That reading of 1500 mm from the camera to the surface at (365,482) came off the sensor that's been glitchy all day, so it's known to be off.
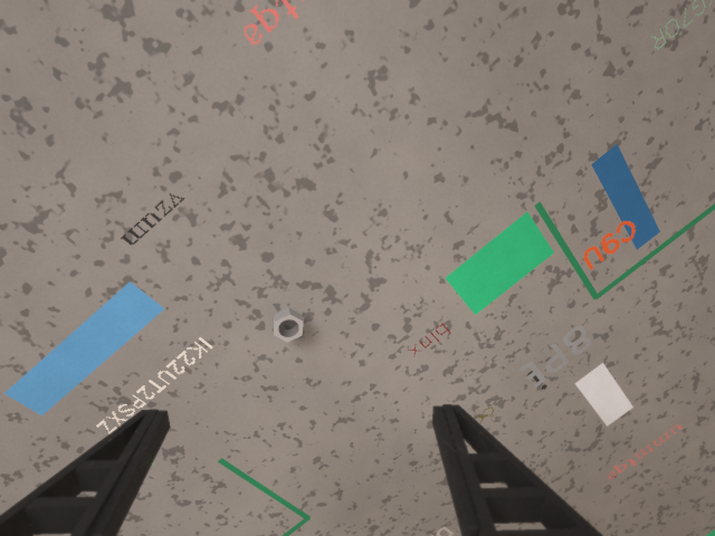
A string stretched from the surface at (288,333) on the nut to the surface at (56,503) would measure 91 mm.
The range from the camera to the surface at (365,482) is 211 mm.
